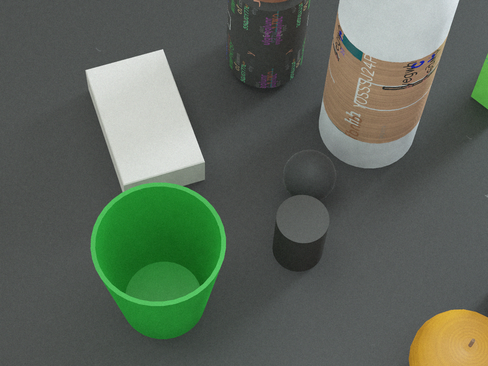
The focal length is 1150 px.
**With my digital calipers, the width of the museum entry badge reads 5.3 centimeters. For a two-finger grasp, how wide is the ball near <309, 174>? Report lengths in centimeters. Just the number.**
3.9

